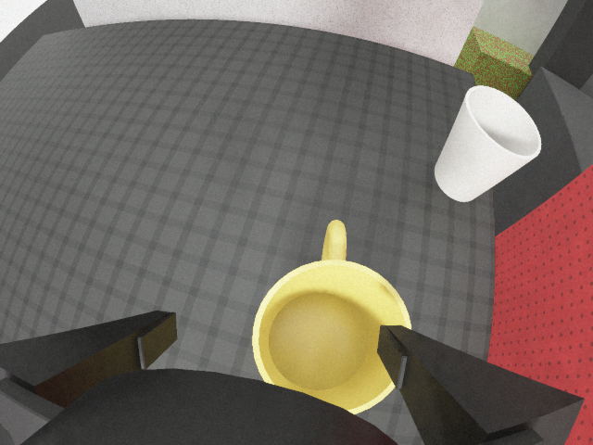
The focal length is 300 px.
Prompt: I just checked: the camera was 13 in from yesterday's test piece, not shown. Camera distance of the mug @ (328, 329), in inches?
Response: 8.4

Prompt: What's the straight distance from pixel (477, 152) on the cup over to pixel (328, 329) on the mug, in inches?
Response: 7

